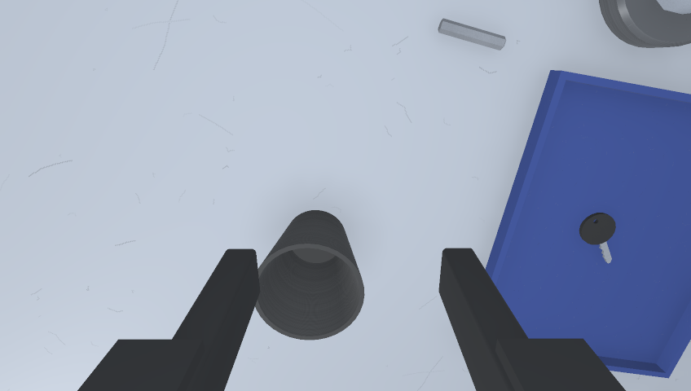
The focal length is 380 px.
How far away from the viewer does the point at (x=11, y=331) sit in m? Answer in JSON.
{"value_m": 0.343}
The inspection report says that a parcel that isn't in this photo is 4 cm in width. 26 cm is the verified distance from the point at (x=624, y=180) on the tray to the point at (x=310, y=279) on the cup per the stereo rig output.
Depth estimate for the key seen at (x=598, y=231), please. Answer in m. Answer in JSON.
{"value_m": 0.312}
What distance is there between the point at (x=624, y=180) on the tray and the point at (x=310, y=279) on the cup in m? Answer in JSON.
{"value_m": 0.26}
